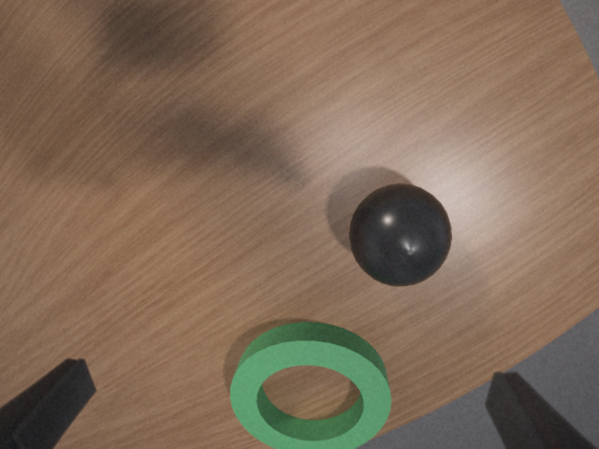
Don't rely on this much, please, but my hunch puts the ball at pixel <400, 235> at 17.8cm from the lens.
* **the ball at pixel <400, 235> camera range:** 17cm
